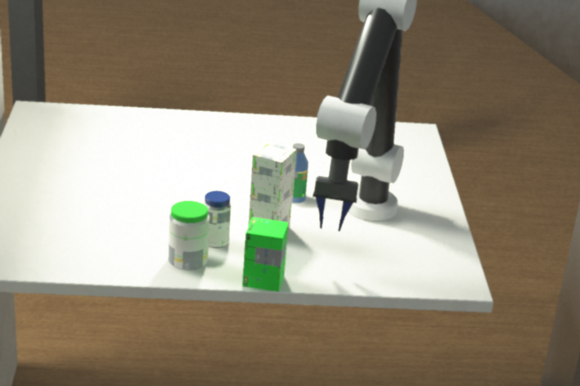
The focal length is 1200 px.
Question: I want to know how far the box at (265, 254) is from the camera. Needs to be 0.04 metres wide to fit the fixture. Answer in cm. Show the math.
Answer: Real size ≈ 8.7 cm
Edge pixels: (244, 253), (286, 256)
Size in pixels = √((286 - 244)² + (256 - 253)²) = 42 px
Distance from the camera = focal length × real size / size in pixels = 1200 × 8.7 / 42 = 248.6 cm
